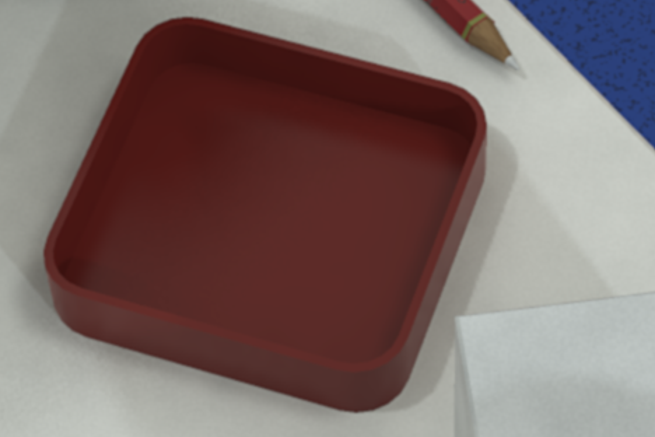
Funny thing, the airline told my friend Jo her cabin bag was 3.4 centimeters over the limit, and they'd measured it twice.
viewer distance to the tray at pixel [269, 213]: 69.1 centimeters
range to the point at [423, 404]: 66.4 centimeters
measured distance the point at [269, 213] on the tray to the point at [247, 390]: 4.8 centimeters
